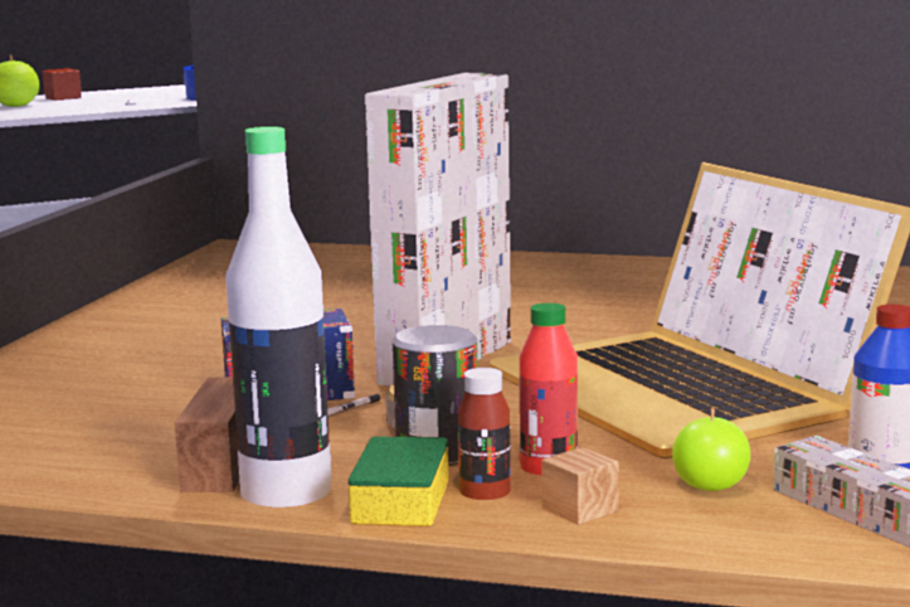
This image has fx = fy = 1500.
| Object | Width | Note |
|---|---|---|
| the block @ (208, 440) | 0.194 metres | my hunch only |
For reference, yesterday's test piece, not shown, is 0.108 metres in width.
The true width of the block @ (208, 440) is 0.049 metres.
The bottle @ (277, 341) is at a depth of 1.186 metres.
